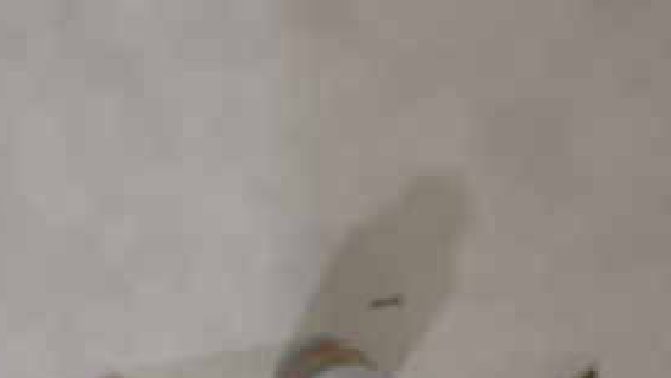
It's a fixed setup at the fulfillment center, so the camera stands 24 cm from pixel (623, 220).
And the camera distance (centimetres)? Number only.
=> 24
